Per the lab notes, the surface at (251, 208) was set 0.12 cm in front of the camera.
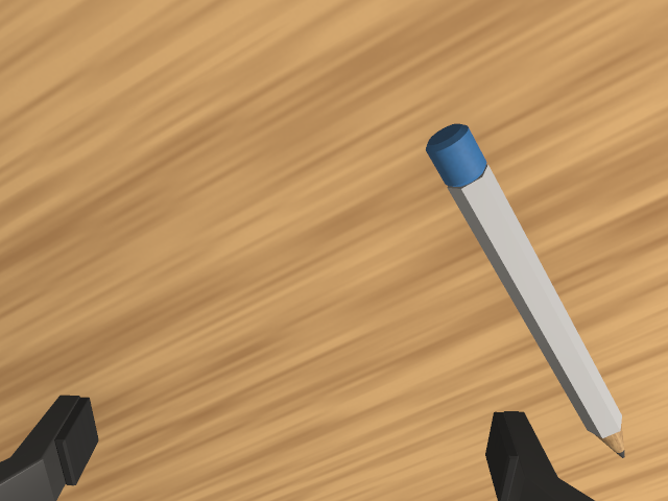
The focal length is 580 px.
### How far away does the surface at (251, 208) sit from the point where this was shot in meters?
Roughly 0.121 m. The 0.12 cm figure must have the wrong number or unit.

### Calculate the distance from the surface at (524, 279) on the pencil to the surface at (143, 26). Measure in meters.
0.089 m.

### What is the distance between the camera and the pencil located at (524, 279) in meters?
0.12 m.

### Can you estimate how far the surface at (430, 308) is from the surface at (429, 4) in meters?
0.064 m.

